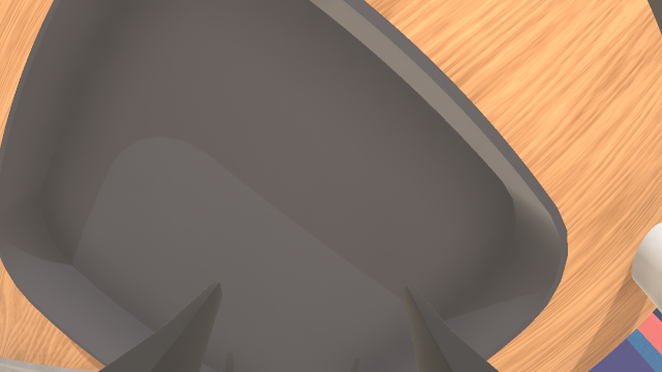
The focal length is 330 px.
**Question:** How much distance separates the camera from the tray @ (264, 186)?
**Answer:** Approximately 0.15 meters.

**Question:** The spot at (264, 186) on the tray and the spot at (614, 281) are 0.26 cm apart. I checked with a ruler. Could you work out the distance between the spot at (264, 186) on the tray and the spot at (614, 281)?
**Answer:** It looks closer to 0.259 meters, so I'd double-check that 0.26 cm.

